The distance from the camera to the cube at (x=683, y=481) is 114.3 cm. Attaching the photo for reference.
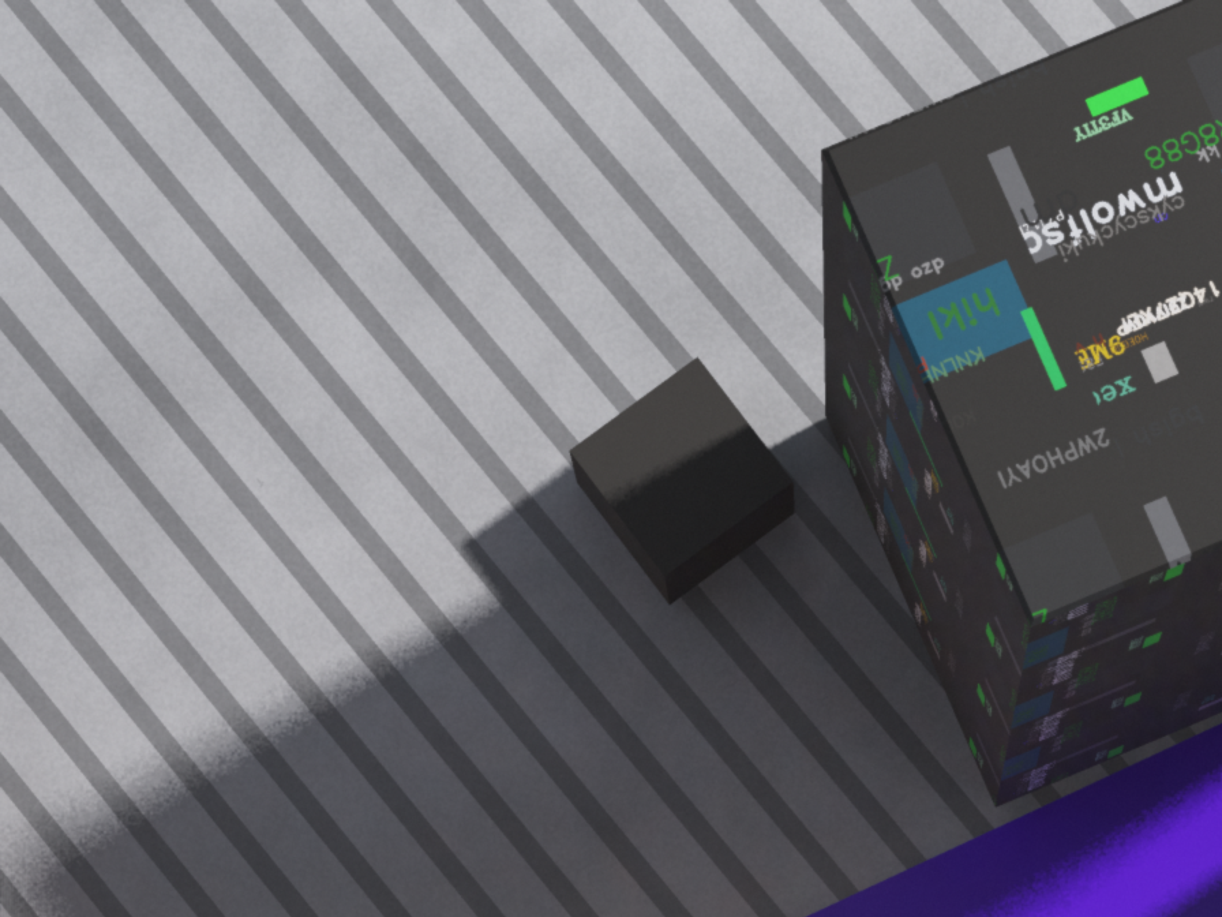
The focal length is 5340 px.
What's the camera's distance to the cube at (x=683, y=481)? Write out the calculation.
Distance from the camera = 114.3 cm, as given
So the depth is 114.3 cm.
